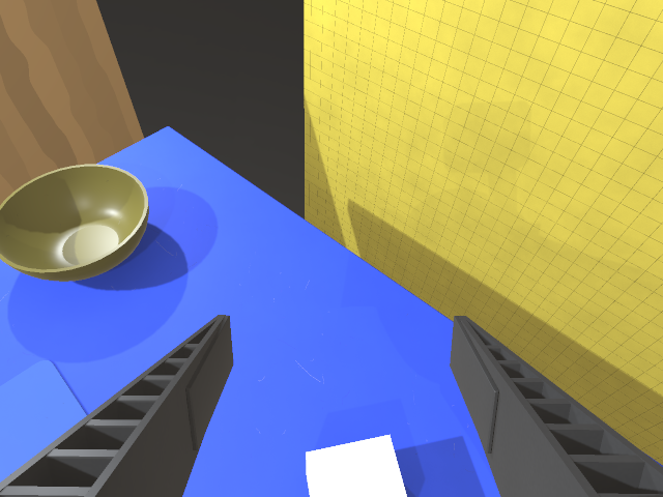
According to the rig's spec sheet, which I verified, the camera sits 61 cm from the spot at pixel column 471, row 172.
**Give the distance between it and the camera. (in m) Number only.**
0.61

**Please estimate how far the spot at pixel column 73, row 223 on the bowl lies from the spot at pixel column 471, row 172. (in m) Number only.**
0.486

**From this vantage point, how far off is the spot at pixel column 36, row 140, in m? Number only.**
0.54

